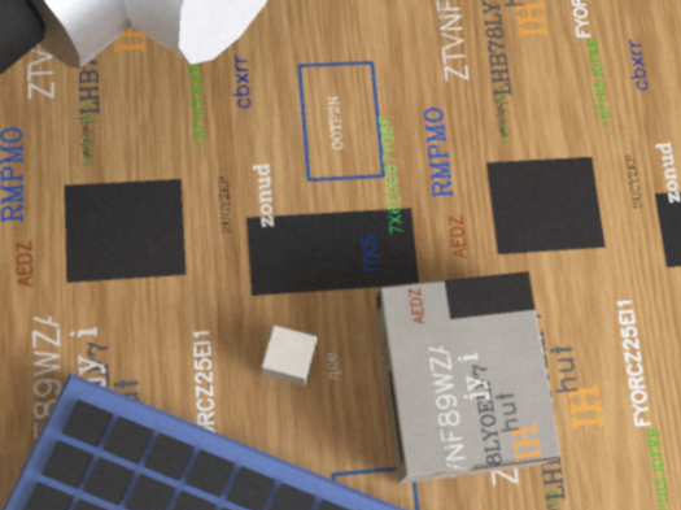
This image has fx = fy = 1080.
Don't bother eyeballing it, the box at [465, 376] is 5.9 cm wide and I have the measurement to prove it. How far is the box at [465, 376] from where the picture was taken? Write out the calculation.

Physical size = 5.9 cm (as stated)
Endpoints: (386, 386), (544, 364)
Apparent size = √((544 - 386)² + (386 - 364)²) = 160 px
Depth = focal length · physical size / apparent size = 1080 · 5.9 / 160 = 39.8 cm
